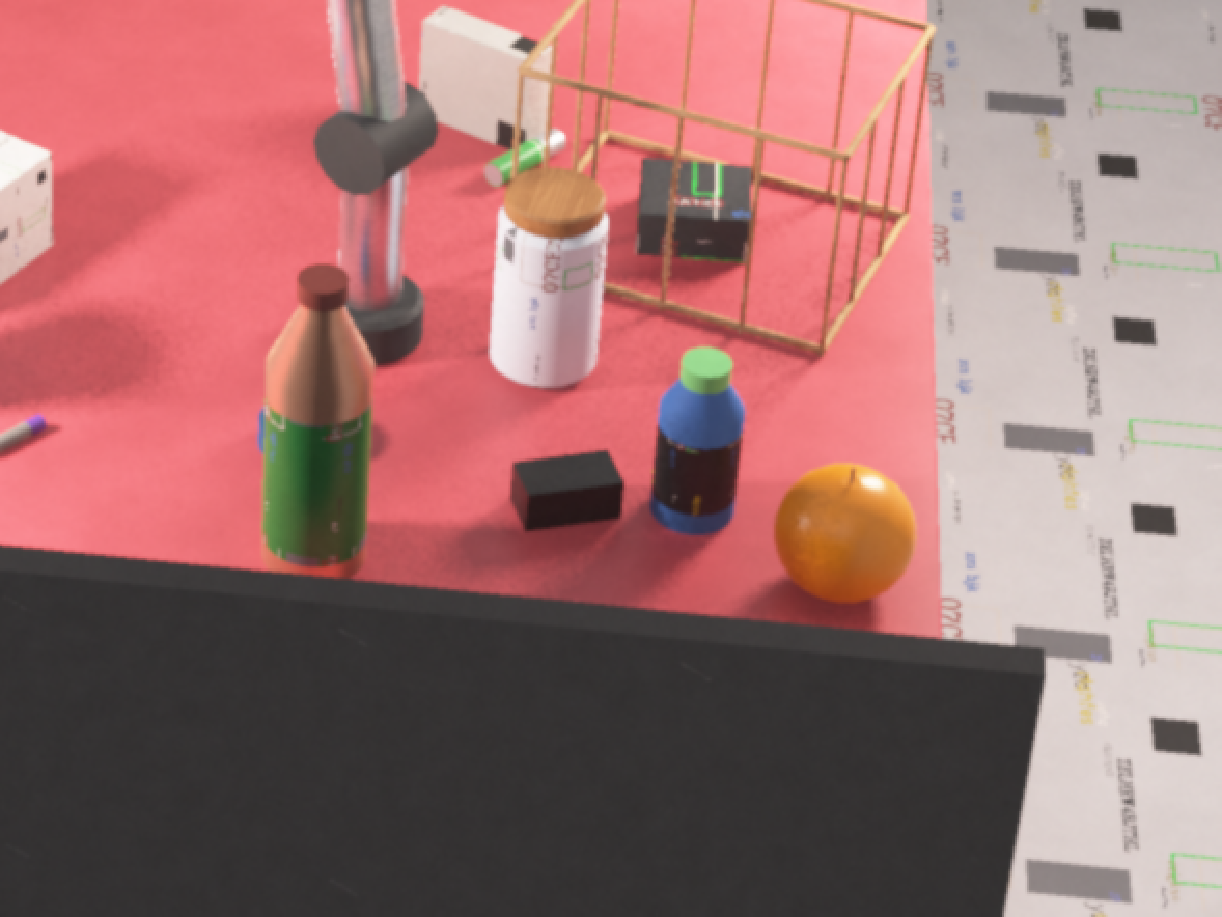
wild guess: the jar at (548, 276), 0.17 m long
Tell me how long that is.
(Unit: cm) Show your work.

Distance ≈ 241.9 cm
Opposite edges: (542, 387), (556, 168)
Size in the image = √((556 − 542)² + (387 − 168)²) = 219 px
Focal length ≈ 3810 px
True size = distance × size in the image / focal length = 241.9 × 219 / 3810 = 13.9 cm
